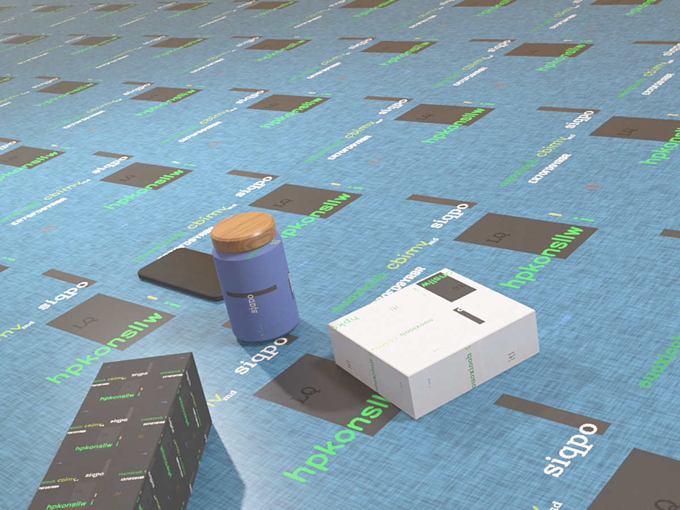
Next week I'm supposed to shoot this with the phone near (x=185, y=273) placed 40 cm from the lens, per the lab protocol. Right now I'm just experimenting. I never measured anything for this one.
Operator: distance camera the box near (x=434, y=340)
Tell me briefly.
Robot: The camera is 78.3 cm from the box near (x=434, y=340).
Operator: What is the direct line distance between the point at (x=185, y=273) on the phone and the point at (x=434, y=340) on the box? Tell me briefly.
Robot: Close to 37.6 cm.
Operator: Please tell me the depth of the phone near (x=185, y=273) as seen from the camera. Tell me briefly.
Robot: Approximately 106.5 cm.
